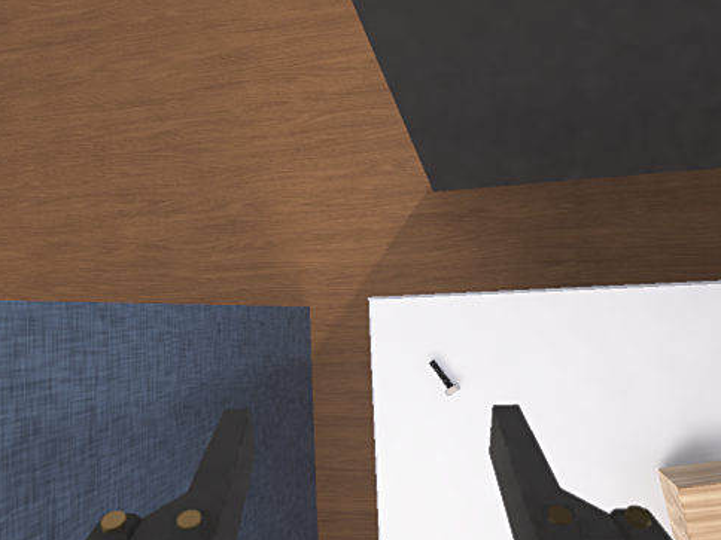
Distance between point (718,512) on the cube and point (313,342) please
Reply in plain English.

~95.5 cm

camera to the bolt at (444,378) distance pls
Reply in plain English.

38.3 cm, roughly.

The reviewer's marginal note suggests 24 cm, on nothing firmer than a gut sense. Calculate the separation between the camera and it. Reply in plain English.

Maybe 38.3 cm.

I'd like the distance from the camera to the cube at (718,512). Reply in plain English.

The cube at (718,512) sits about 31.8 cm away.

